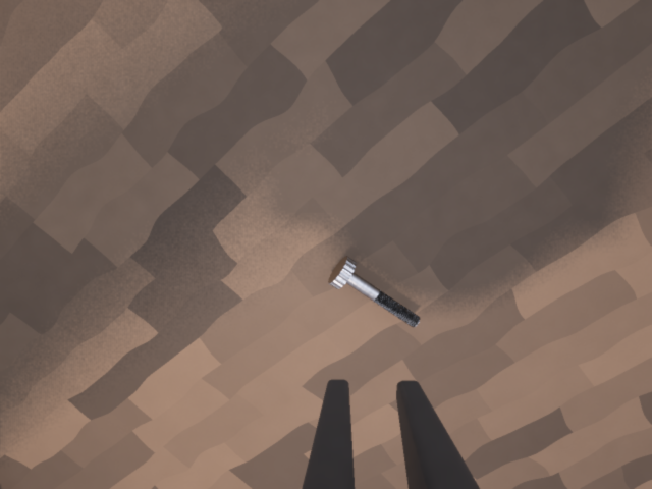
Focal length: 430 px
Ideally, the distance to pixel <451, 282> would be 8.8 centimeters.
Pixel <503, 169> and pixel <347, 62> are 6.2 centimeters apart.
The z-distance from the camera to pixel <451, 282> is 15.9 centimeters.
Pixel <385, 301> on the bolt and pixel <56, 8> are 14.2 centimeters apart.
